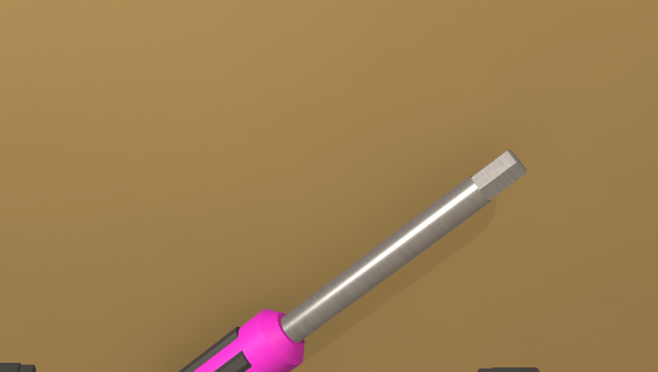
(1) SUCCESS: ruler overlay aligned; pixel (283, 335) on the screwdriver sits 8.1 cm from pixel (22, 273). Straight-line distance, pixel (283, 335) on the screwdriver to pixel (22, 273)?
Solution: 8.1 cm
